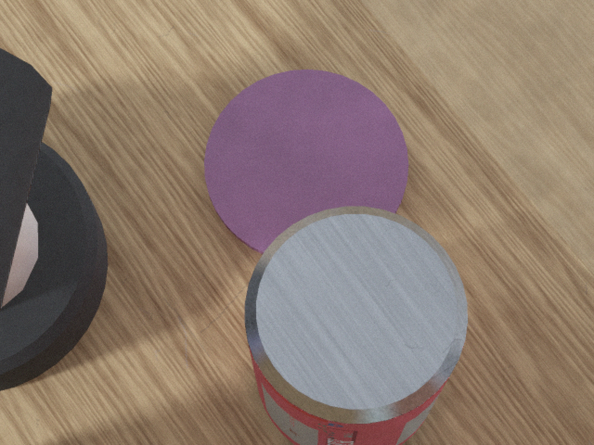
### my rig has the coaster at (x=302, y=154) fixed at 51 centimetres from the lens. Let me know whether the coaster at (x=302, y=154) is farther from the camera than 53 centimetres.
No.

